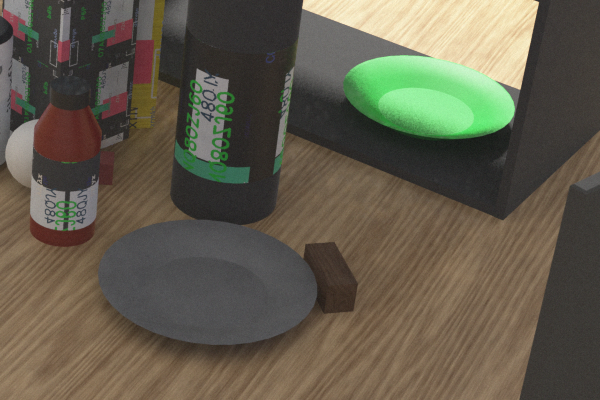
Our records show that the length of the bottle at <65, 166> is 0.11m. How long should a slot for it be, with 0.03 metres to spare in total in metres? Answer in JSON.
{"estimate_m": 0.14}

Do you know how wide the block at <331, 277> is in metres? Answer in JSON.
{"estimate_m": 0.02}

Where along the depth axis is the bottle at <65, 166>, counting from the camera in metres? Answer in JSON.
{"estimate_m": 1.05}

